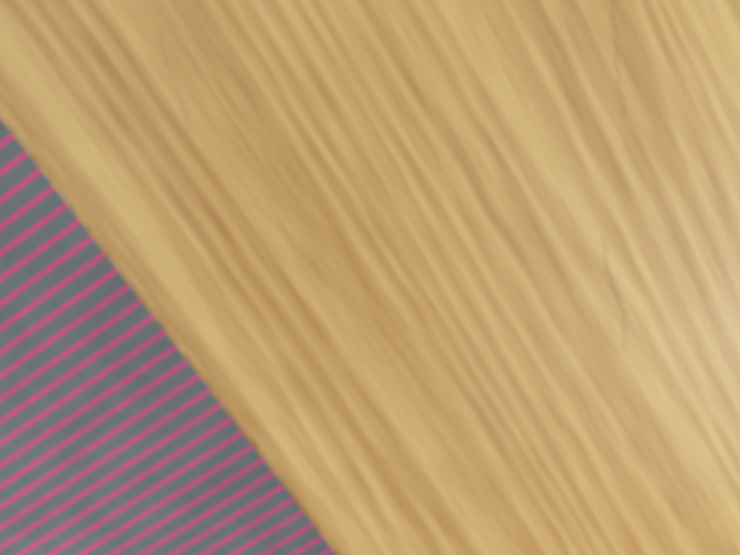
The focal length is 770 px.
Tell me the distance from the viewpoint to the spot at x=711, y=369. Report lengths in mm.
215
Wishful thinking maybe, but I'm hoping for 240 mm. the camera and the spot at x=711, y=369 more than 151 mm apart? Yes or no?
yes
